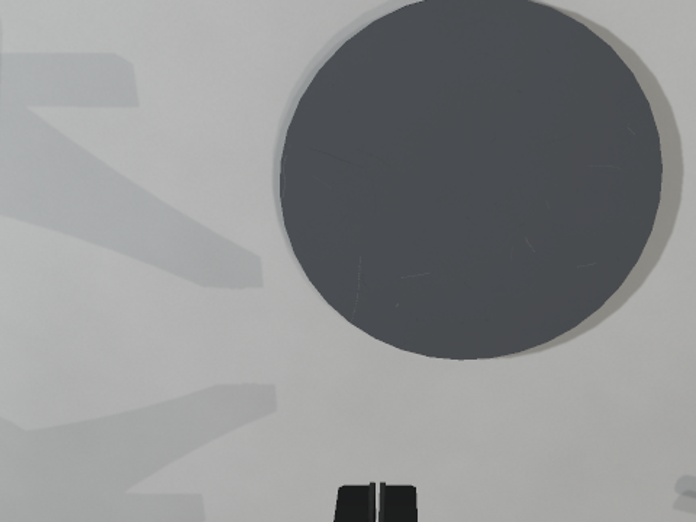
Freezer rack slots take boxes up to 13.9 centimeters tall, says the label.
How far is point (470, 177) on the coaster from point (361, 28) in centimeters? 4.5 cm
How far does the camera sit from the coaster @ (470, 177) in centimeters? 16.7 cm
